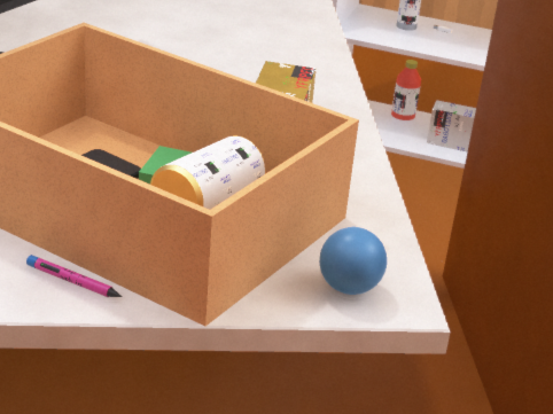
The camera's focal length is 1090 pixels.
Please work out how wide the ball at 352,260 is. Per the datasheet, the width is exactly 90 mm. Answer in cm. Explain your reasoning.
Real size = 9.0 cm (your figure)
Answer: 9.0 cm
